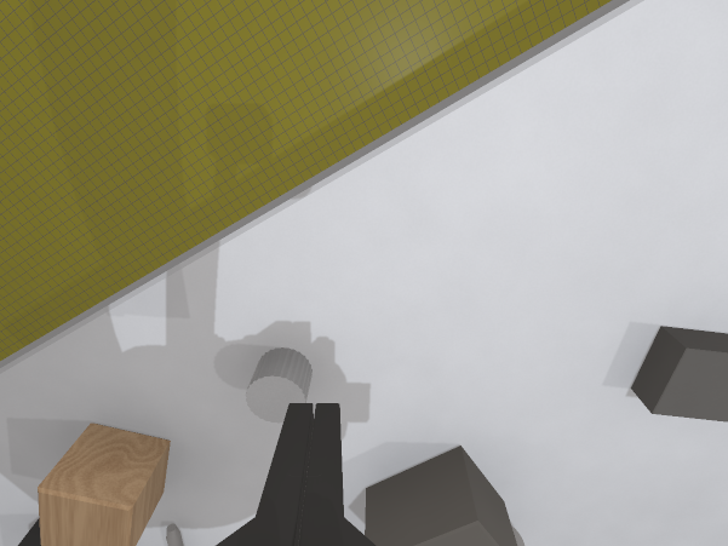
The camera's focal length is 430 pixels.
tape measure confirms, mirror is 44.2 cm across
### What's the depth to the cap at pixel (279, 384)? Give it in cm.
17.4

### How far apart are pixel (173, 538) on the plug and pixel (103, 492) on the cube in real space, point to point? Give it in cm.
7.7

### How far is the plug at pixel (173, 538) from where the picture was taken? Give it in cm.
23.8

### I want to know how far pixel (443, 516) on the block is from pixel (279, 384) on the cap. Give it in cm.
9.4

